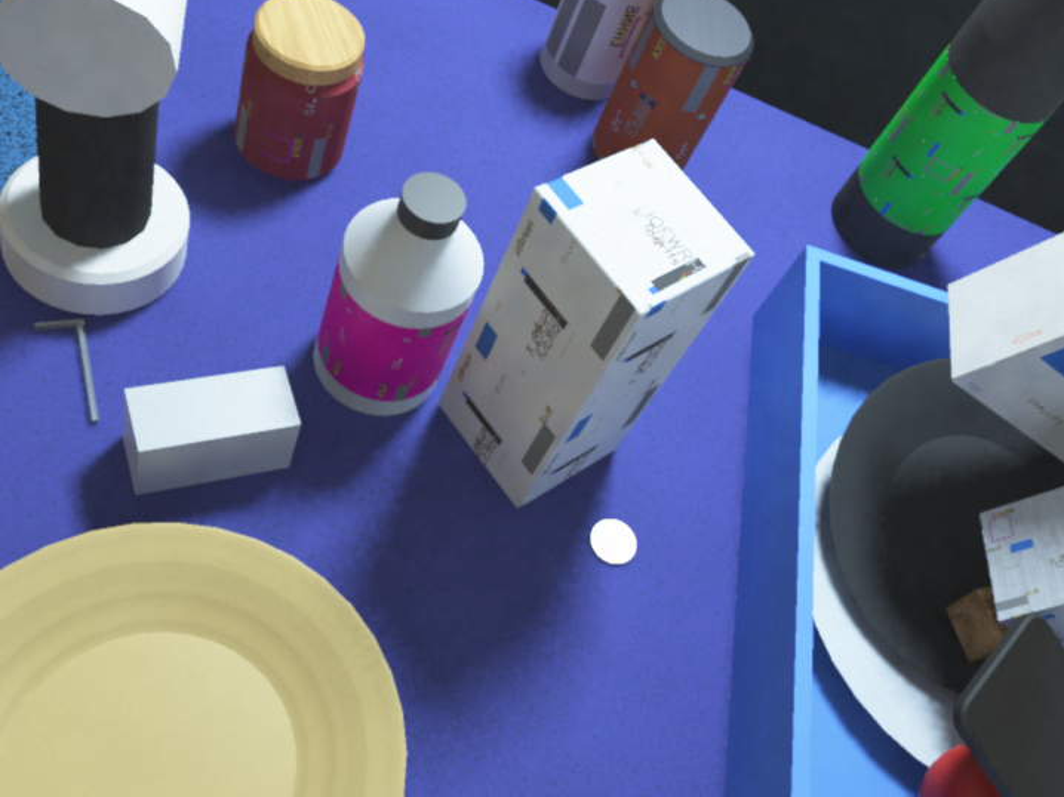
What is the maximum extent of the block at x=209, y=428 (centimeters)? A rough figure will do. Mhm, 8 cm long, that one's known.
8 cm
